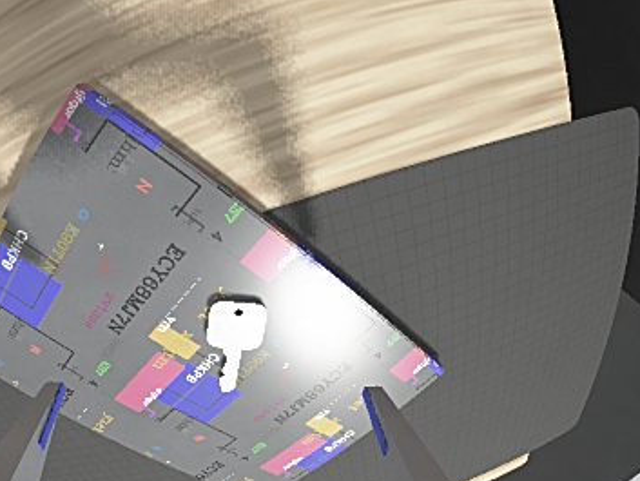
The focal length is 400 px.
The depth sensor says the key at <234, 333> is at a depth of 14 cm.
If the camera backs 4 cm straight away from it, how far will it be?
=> 18 cm.
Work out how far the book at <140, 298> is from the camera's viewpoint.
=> 12.9 cm.
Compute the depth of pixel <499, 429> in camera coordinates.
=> 23.3 cm.
